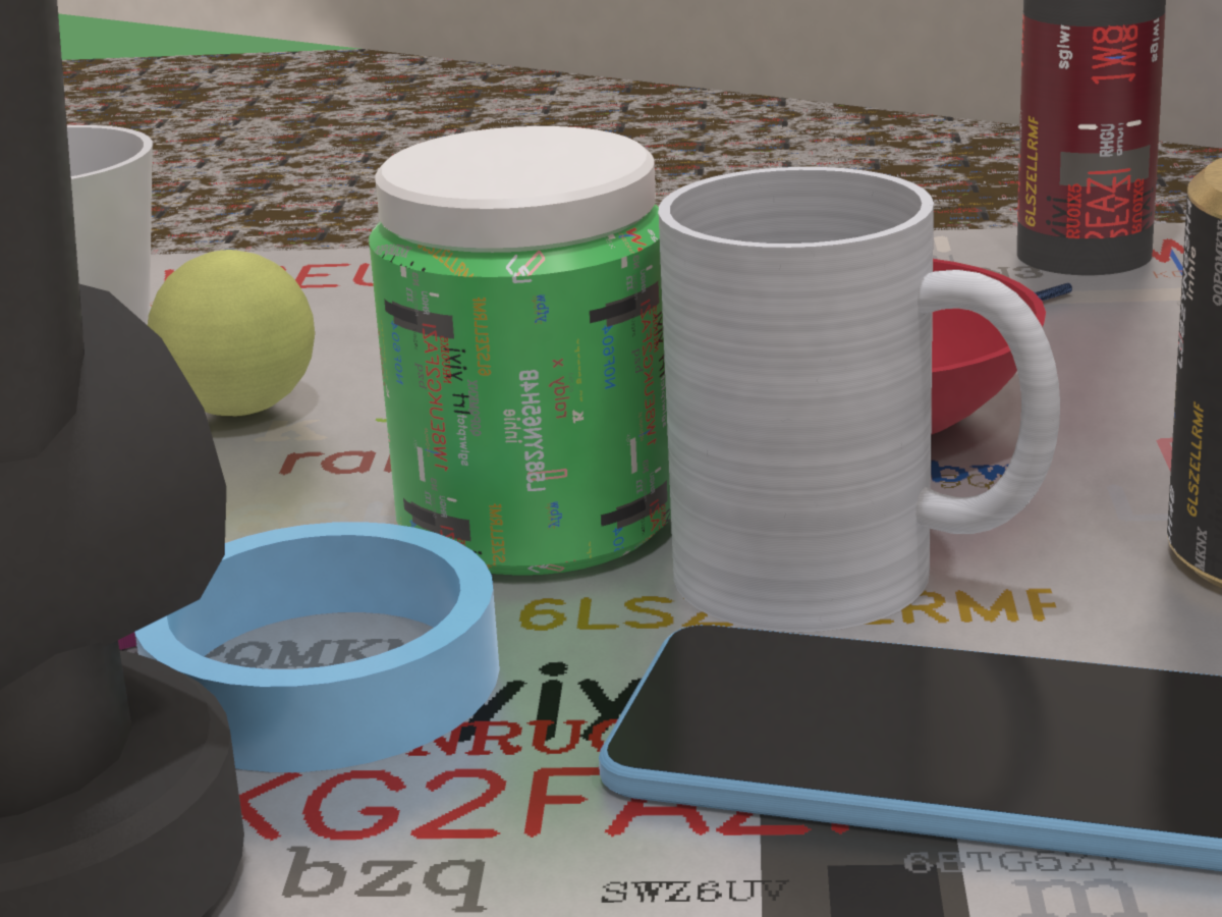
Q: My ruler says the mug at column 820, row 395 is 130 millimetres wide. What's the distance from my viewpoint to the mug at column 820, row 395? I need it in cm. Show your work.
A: Physical span = 13.0 cm (as stated)
Opposite edges: (666, 405), (1058, 388)
Apparent span = sqrt((1058 - 666)^2 + (405 - 388)^2) = 392 px
Focal length ≈ 2150 px
Depth = focal length * physical span / apparent span = 2150 * 13.0 / 392 = 71.3 cm
